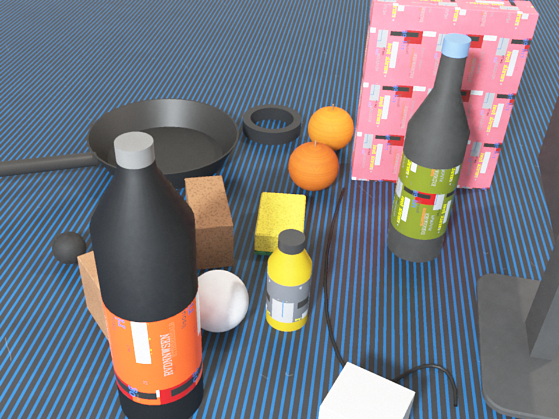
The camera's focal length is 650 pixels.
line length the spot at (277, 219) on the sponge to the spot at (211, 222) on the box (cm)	10.4
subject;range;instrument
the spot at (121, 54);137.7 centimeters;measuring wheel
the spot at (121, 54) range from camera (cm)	137.7
